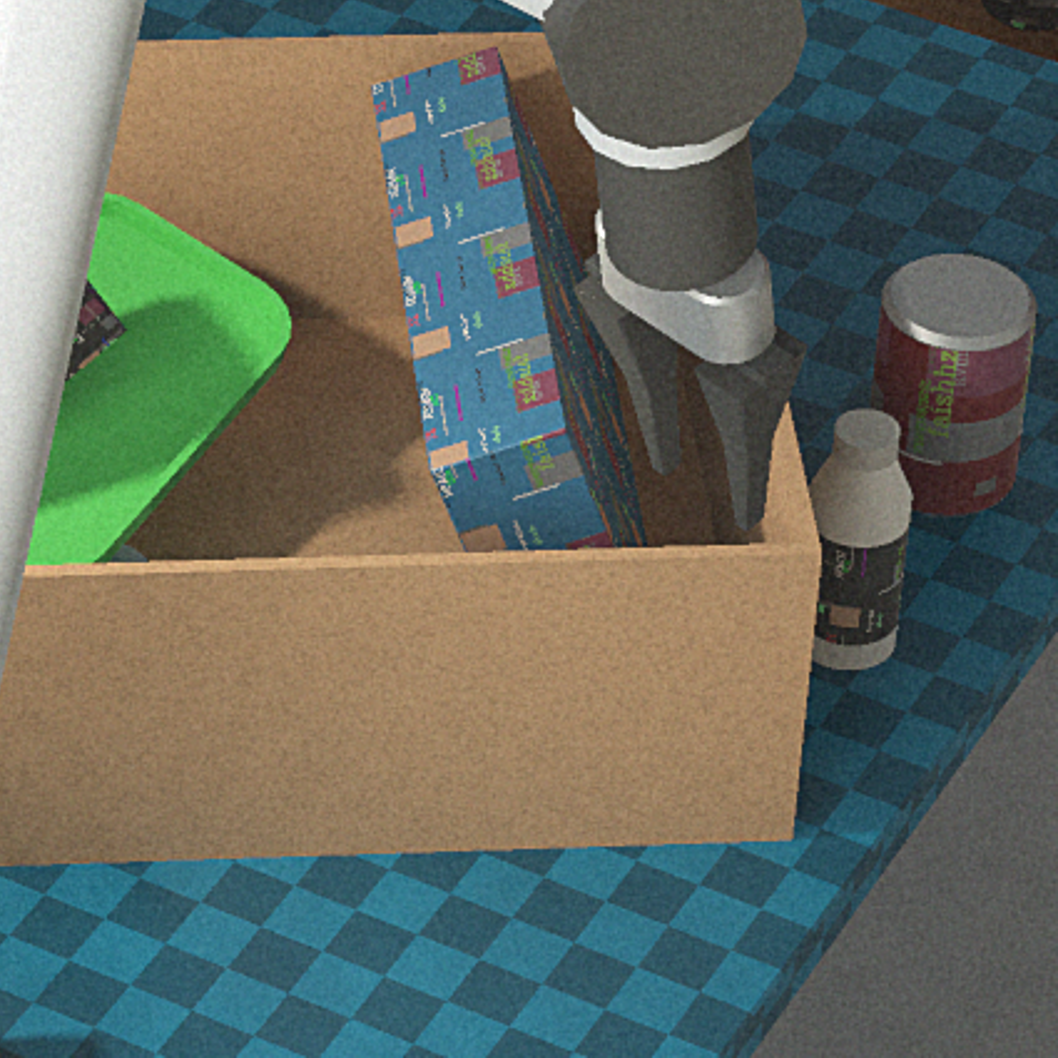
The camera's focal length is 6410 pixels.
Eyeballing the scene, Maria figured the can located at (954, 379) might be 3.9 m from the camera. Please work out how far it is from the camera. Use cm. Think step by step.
Real size: about 7.2 cm
Opposite edges: (874, 376), (1025, 395)
Size in pixels = sqrt((1025 - 874)^2 + (395 - 376)^2) = 152 px
Distance from the camera = focal length * real size / size in pixels = 6410 * 7.2 / 152 = 303.6 cm
